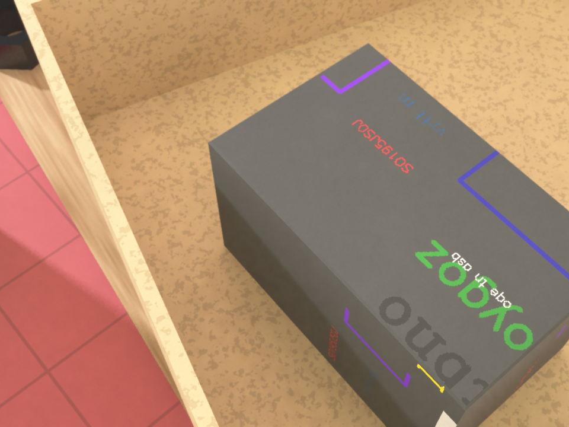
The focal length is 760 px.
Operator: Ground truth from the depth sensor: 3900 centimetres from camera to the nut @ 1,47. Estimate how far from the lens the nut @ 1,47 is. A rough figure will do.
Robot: It looks closer to 36 centimetres, so I'd double-check that 3900 centimetres.
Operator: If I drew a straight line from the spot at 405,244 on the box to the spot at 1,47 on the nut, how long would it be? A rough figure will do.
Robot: About 23 centimetres.
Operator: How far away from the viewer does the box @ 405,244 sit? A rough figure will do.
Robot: About 23 centimetres.
